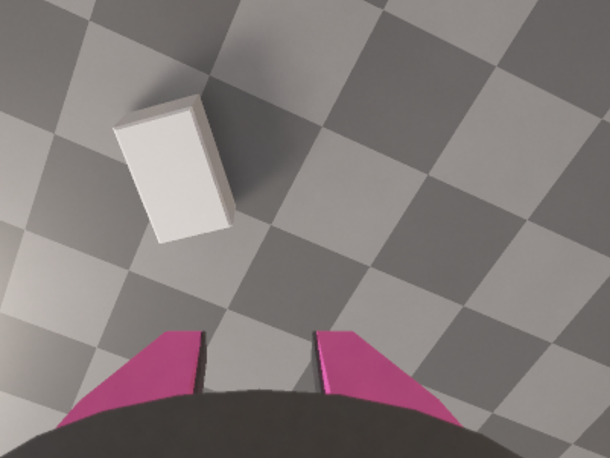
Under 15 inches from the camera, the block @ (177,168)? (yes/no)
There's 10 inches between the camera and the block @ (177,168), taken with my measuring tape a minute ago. Yes
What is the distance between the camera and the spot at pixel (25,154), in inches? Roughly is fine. The spot at pixel (25,154) sits 11 inches from the camera.
